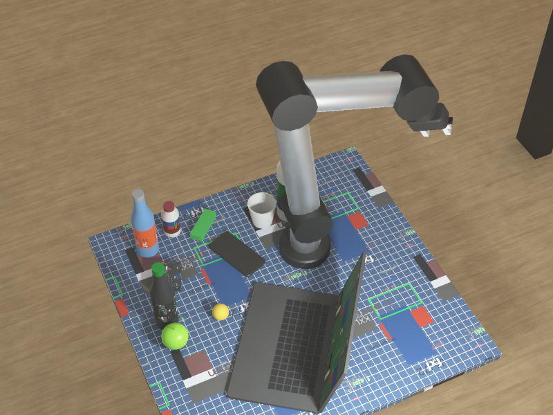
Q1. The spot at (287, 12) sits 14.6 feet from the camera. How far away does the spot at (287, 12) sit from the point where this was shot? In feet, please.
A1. From what you told me, 14.6 feet.

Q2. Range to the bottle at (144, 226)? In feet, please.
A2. That's 7.7 feet.

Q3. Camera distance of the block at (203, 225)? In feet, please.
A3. The depth is 8.2 feet.

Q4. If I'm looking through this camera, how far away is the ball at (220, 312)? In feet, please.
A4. 7.6 feet from the camera.

